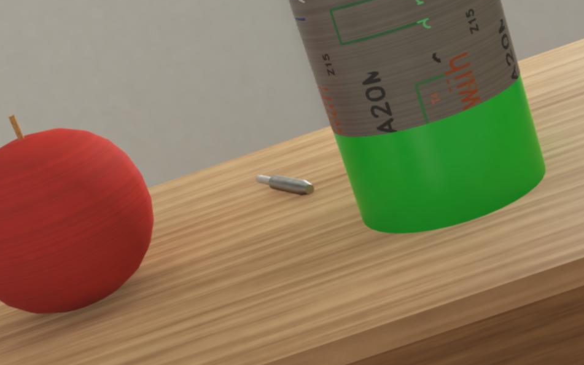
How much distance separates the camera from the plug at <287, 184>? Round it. 46 cm from the camera.
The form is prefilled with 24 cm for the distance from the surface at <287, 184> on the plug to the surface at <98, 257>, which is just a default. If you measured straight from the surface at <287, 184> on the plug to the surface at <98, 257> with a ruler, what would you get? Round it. approx 11 cm
